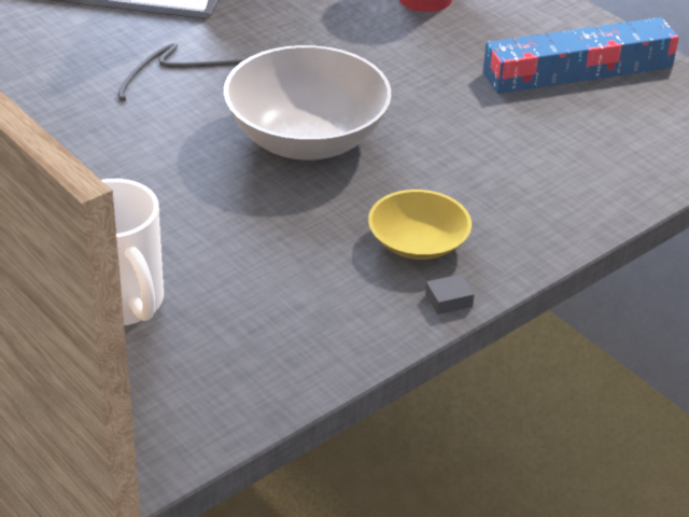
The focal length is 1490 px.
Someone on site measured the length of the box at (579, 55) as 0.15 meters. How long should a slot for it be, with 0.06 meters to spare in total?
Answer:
0.21 meters
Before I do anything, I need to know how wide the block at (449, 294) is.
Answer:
0.03 meters
